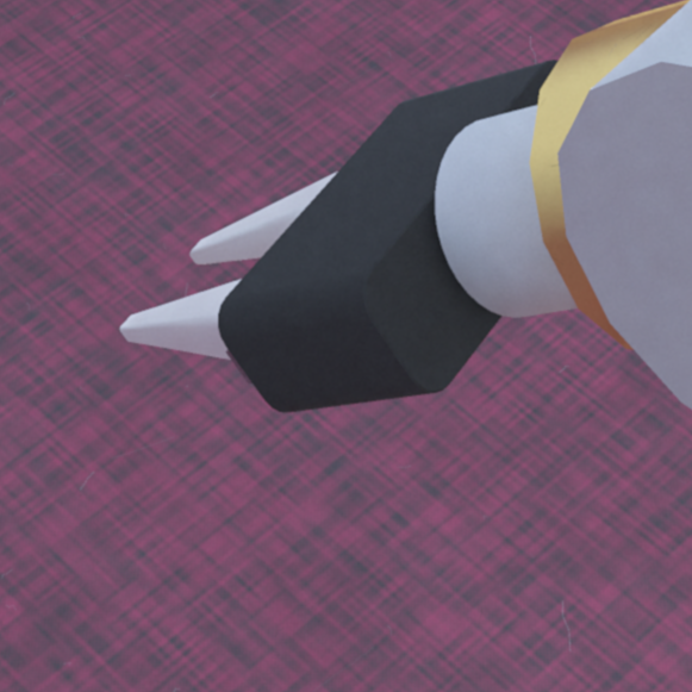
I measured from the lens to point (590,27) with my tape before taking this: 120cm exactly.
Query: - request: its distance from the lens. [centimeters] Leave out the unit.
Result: 120
